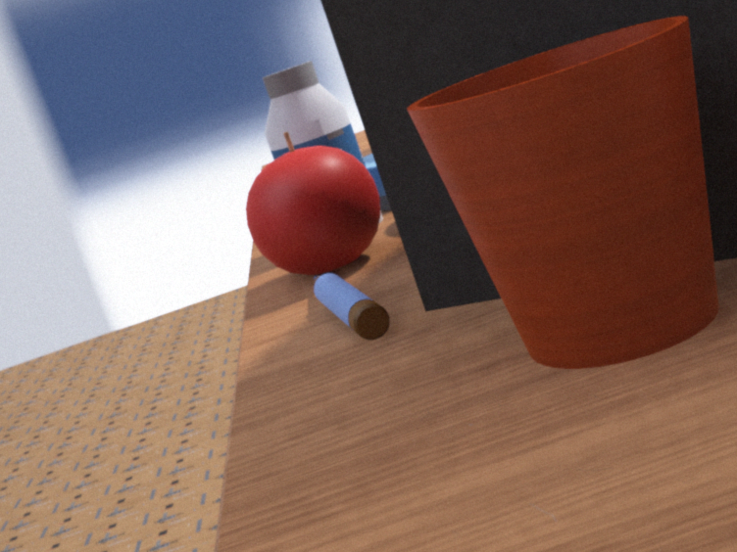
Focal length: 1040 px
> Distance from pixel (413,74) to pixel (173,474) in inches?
About 105.3 inches, straight-line.
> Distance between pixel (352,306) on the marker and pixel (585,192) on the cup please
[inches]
About 5.5 inches.
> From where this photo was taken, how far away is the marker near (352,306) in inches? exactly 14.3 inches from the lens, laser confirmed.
It's 14.3 inches, as stated.
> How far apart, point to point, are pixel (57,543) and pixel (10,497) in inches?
I get 21 inches.
